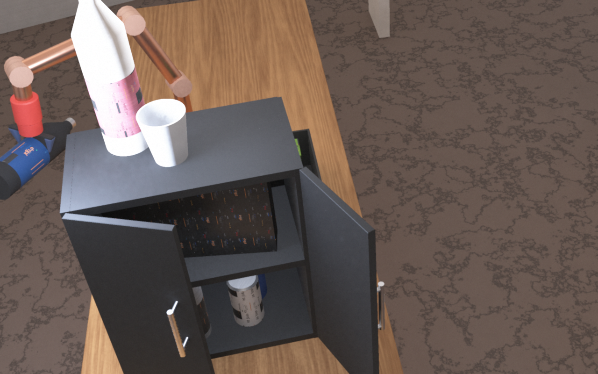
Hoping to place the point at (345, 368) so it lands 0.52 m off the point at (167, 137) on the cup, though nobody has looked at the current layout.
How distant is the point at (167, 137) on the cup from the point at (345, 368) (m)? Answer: Approximately 0.61 m
